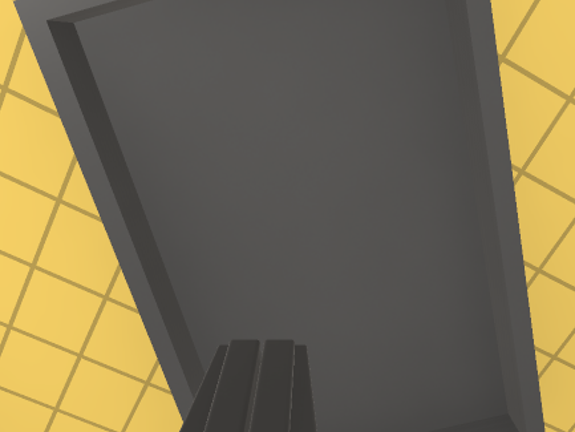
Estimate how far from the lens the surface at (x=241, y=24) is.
That's 5 in.
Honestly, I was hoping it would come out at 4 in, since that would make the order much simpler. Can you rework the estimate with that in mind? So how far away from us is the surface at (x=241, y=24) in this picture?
The depth is 5 in.
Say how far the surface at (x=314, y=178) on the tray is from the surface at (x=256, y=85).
Around 1 in.
